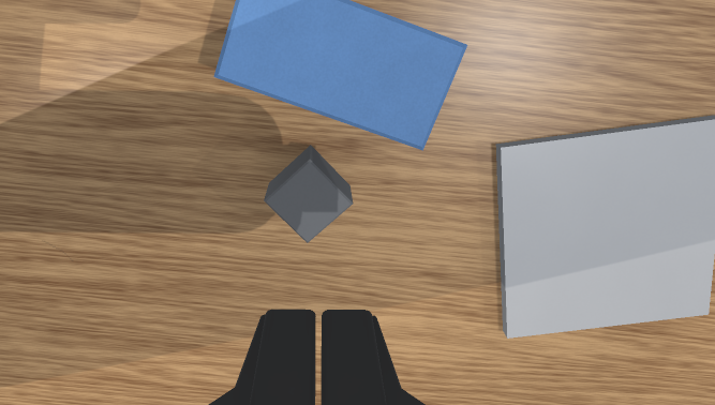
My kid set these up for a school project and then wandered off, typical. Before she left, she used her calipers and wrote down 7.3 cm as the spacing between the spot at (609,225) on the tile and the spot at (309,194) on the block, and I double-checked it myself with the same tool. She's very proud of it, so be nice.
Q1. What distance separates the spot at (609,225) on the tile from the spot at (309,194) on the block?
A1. 7.3 cm

